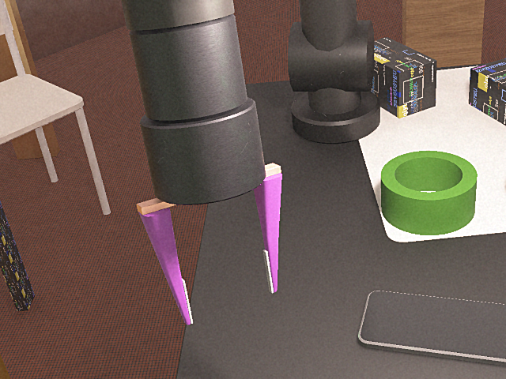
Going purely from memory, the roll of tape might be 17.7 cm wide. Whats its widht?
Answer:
around 10.3 cm
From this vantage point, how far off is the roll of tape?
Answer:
around 77.4 cm
